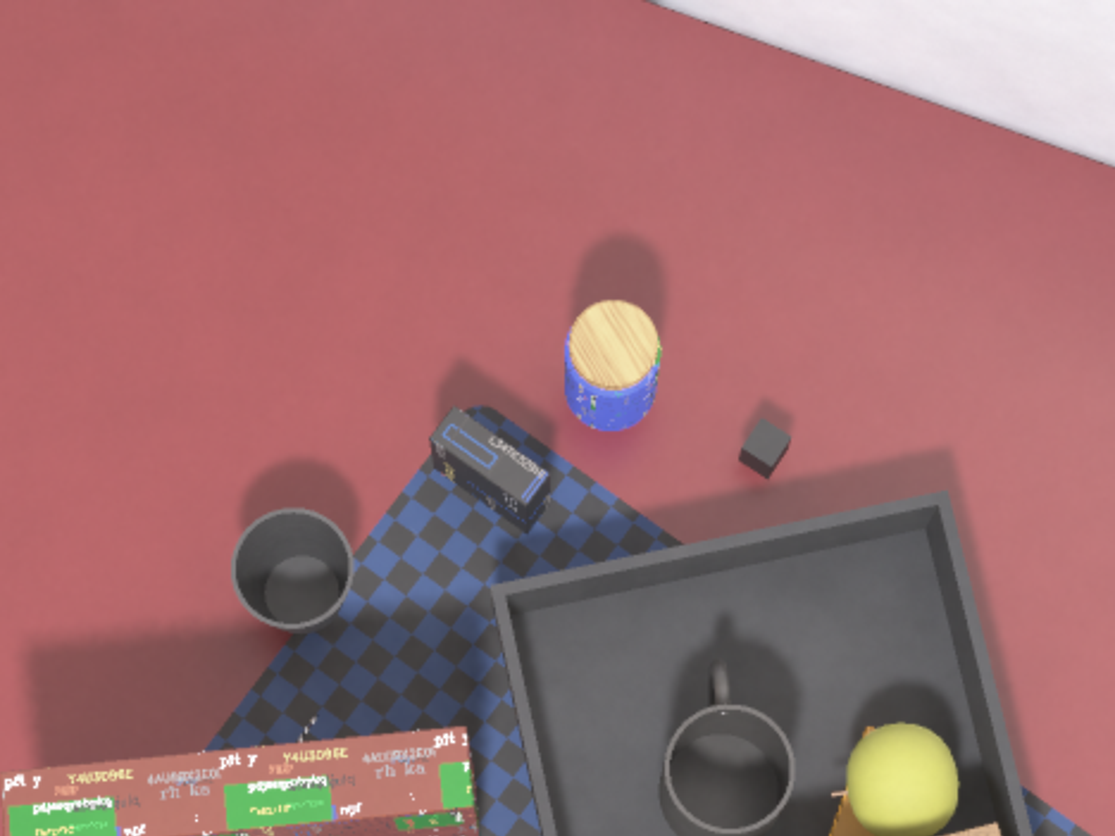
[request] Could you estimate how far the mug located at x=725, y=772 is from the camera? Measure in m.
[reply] About 2.03 meters
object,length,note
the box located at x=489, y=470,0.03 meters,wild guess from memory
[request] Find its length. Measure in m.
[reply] About 0.09 meters
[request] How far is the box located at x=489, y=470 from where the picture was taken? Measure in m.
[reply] About 2 meters
